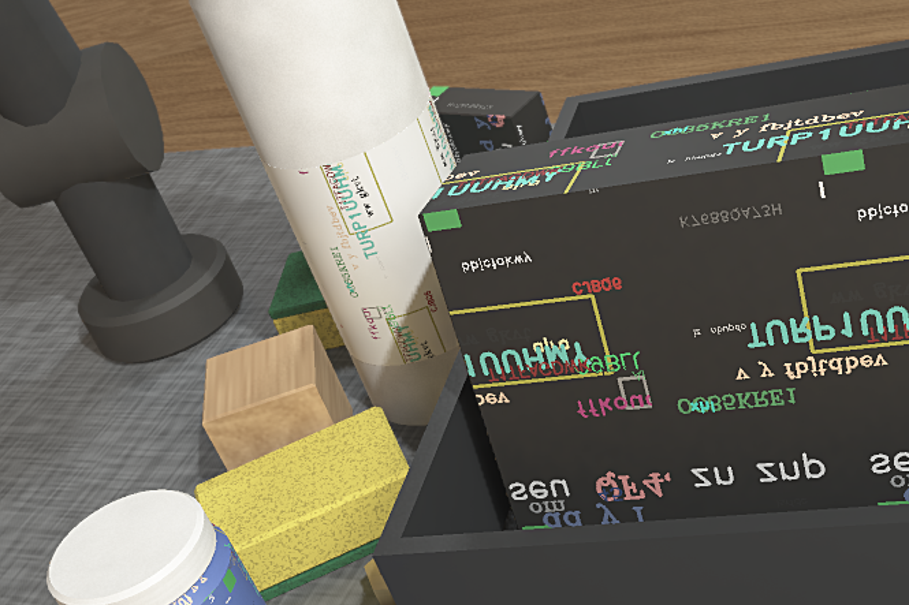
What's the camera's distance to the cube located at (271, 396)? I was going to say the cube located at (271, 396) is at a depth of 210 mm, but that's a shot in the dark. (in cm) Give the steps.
True size ≈ 7.5 cm
Edge pixels: (202, 422), (331, 364)
Size in the image = sqrt((331 - 202)^2 + (422 - 364)^2) = 141 px
Focal length ≈ 1480 px
Depth = focal length * true size / size in the image = 1480 * 7.5 / 141 = 78.7 cm
